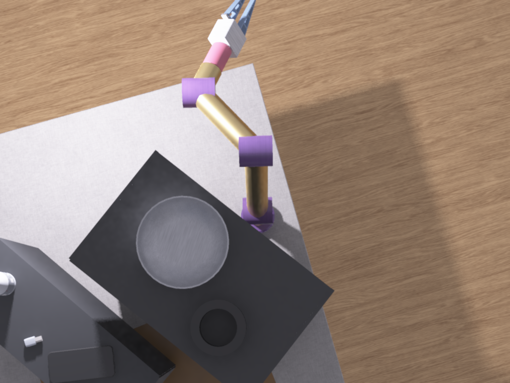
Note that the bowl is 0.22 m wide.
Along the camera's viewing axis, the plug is 2.99 m out.
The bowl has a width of 0.22 m.
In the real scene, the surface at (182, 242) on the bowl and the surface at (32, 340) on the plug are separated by 0.53 m, point to point.
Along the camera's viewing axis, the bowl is 2.76 m out.
